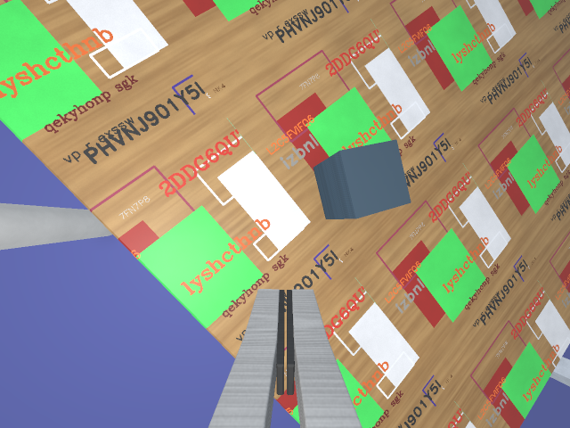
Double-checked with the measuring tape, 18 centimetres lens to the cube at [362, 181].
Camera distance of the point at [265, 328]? approx. 8 centimetres
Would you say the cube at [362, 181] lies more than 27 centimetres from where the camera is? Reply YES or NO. NO
